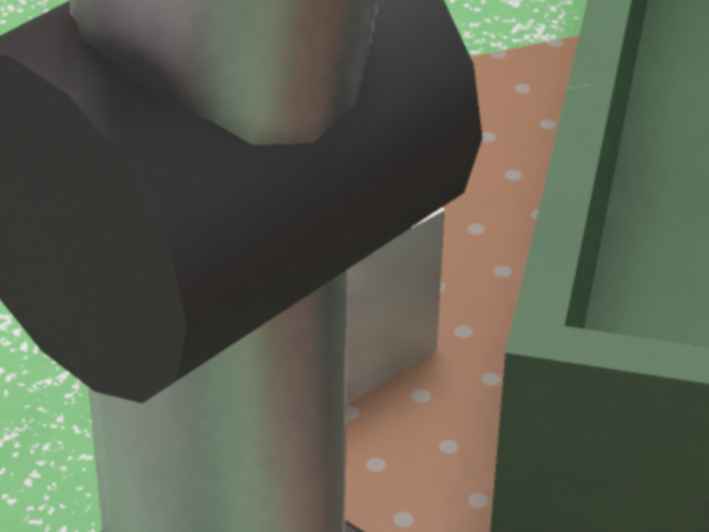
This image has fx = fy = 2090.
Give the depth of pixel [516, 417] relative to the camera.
Around 43 centimetres
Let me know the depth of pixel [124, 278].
Around 31.3 centimetres
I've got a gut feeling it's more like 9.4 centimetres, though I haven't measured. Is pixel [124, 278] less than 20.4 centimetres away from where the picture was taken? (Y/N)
N
